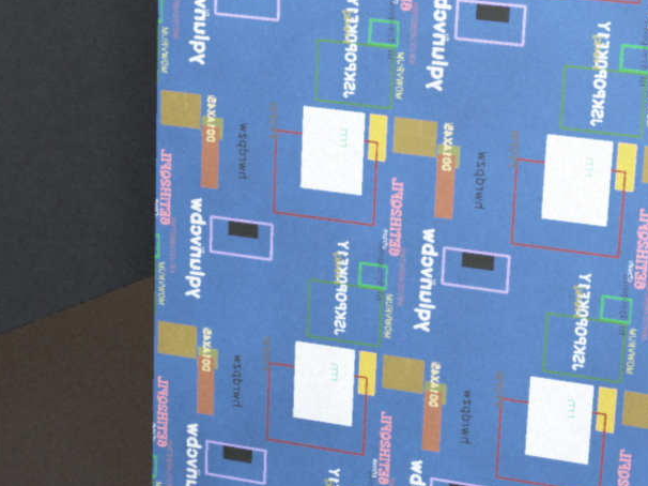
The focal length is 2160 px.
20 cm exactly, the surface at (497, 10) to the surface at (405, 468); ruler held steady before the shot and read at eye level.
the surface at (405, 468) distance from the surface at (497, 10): 20 cm
